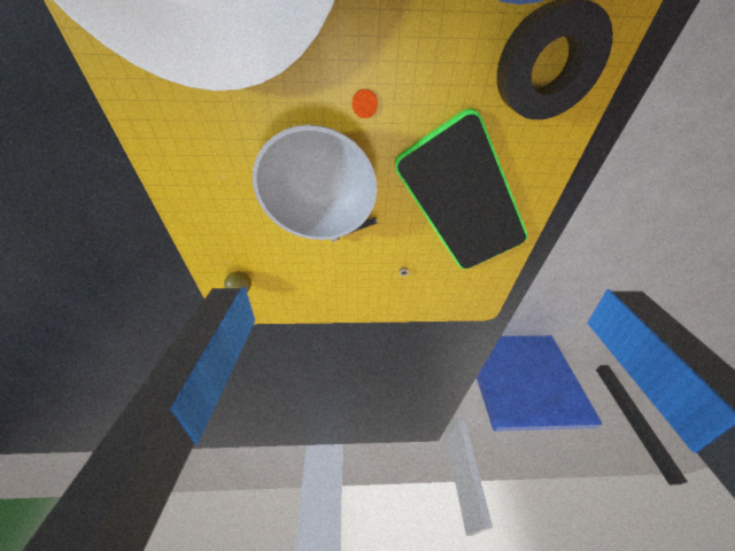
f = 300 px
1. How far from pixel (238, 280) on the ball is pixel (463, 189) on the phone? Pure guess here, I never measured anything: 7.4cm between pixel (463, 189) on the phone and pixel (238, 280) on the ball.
The straight-line distance between pixel (463, 189) on the phone and pixel (238, 280) on the ball is 24.3cm.
